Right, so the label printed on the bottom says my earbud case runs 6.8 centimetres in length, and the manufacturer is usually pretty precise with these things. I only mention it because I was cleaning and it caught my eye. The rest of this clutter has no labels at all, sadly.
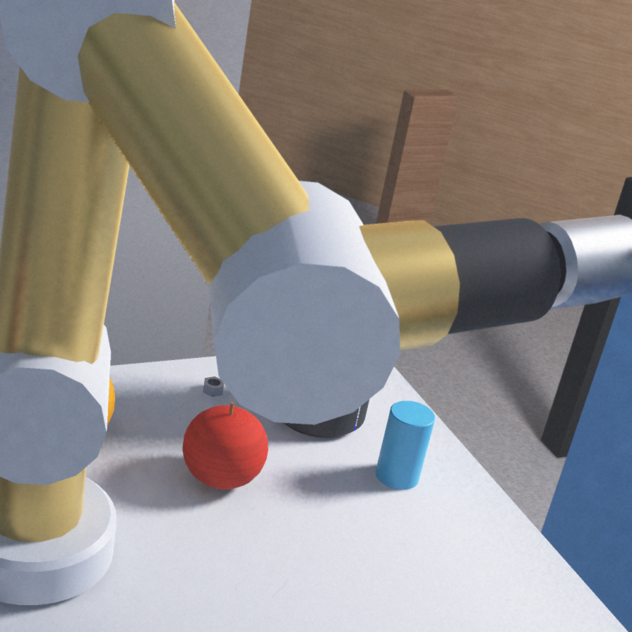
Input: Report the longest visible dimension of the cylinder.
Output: 6.7 centimetres
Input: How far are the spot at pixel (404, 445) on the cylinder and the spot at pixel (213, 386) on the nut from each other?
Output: 17.5 centimetres
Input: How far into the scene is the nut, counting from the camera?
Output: 94.3 centimetres
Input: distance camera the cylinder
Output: 85.5 centimetres
